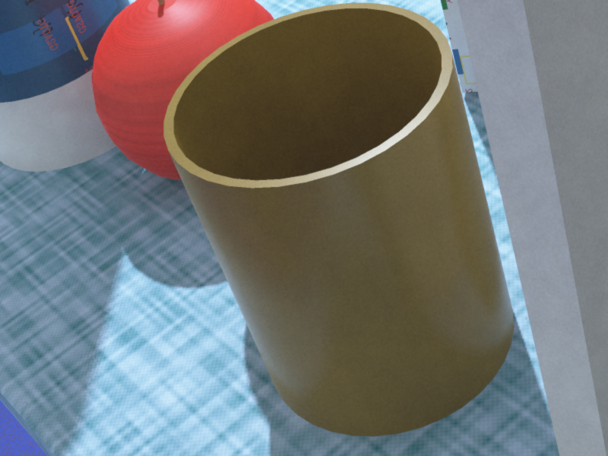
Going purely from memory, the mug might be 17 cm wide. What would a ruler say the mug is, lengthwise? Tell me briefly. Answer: I make the mug about 13.5 cm.
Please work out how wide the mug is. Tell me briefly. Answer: Something like 8.2 cm.
